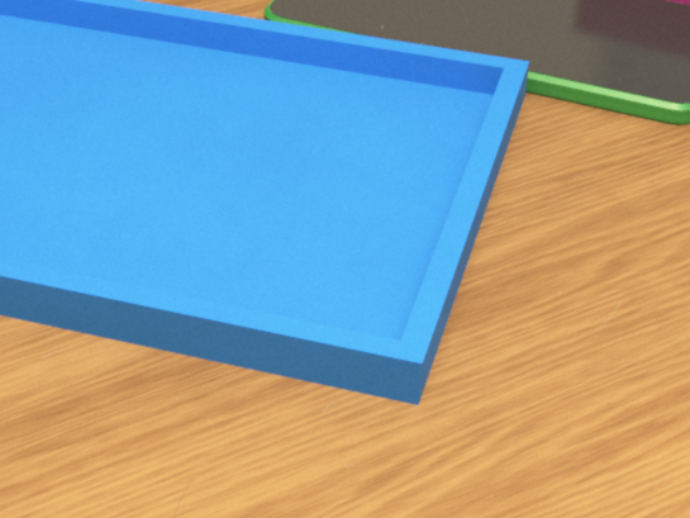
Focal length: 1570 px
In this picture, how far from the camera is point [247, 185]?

482 millimetres

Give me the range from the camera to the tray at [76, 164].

488 millimetres

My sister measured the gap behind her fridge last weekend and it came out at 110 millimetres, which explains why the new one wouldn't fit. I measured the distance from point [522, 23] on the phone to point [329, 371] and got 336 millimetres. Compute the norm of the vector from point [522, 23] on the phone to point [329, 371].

336 millimetres

